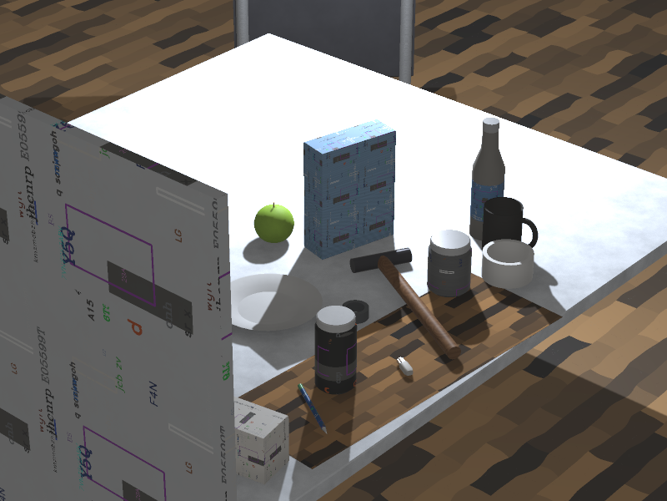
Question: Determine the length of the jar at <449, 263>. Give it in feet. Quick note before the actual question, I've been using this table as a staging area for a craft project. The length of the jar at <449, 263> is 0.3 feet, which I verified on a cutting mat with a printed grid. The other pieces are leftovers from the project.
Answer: 0.3

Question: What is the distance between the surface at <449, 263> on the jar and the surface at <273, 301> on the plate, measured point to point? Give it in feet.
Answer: 0.8

